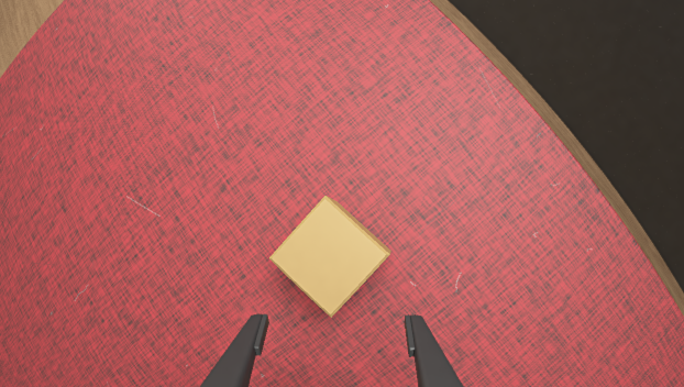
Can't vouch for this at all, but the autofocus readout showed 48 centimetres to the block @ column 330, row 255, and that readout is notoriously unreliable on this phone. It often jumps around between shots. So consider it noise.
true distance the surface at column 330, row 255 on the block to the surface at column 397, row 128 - 10.5 centimetres
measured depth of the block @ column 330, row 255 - 22.3 centimetres
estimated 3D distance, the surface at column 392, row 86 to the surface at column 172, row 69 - 18 centimetres
